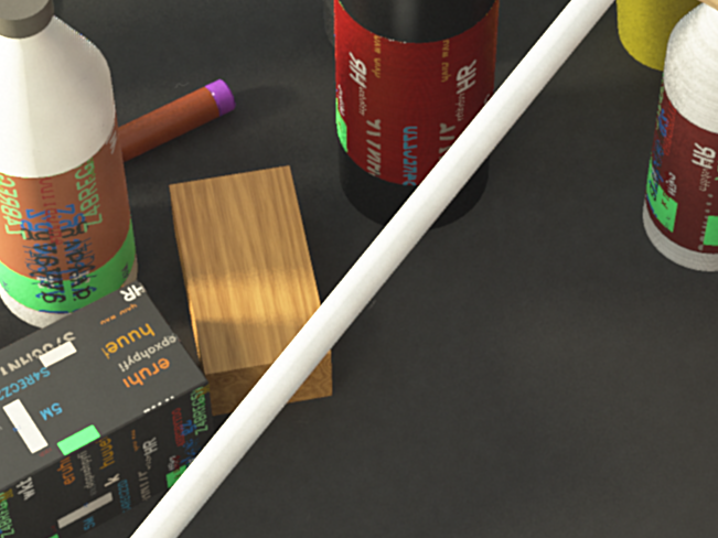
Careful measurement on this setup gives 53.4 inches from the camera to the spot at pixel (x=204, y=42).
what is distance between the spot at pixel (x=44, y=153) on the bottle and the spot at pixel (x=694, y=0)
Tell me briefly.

Straight line: 13.6 inches.

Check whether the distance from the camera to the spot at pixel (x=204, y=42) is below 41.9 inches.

No

